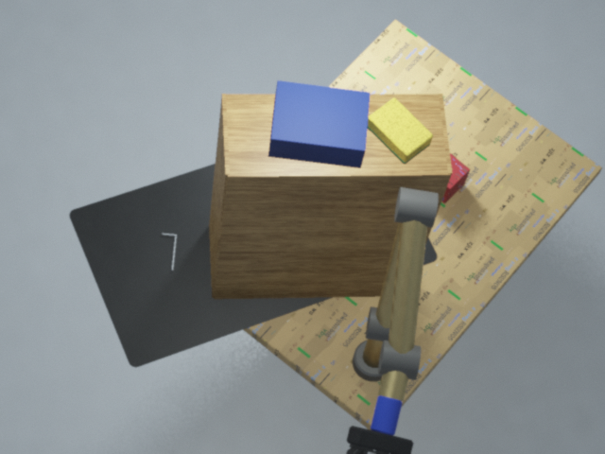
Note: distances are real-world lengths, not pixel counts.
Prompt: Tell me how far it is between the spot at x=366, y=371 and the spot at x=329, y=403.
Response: Approximately 2.6 feet

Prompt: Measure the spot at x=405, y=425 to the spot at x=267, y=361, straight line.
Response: Approximately 1.2 feet

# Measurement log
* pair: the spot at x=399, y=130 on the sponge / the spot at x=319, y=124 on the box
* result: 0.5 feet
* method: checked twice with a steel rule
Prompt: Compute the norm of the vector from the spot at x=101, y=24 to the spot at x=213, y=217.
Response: Approximately 4.6 feet

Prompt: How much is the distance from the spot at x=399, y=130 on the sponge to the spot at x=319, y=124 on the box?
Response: 0.5 feet

